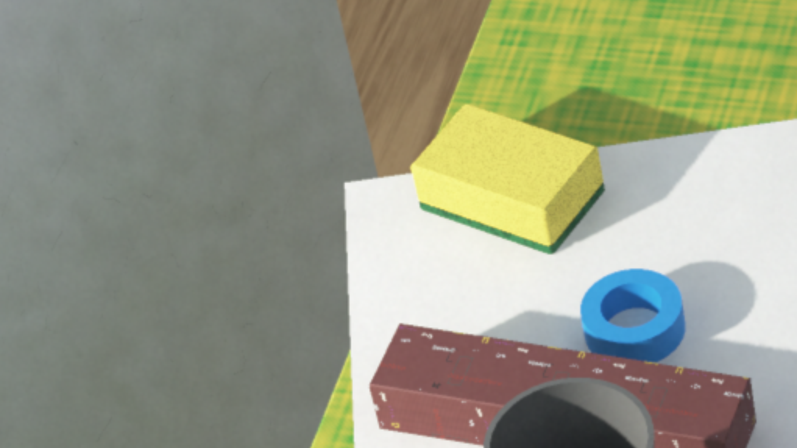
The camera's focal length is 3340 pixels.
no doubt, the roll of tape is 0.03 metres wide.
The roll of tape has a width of 0.03 metres.
